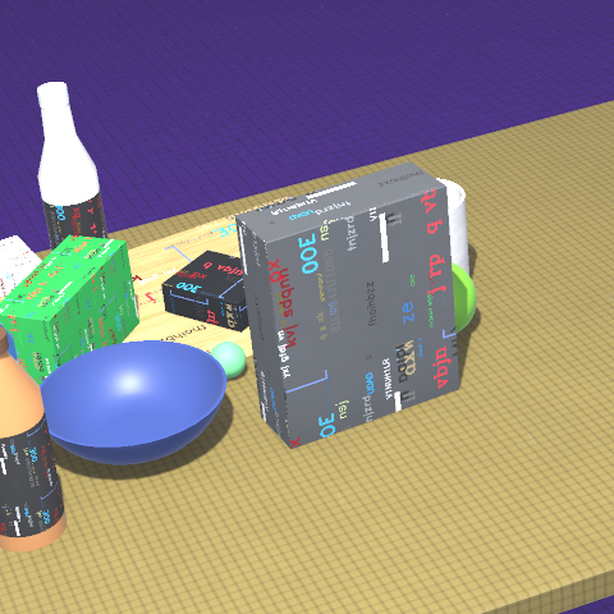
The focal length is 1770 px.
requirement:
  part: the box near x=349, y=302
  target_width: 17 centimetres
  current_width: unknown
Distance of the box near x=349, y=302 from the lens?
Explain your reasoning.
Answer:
True span: about 18.4 cm
Edges: (248, 318), (453, 291)
Span in the image = sqrt((453 - 248)^2 + (318 - 291)^2) = 207 px
Distance from the camera = focal length * true span / span in the image = 1770 * 18.4 / 207 = 157.3 cm
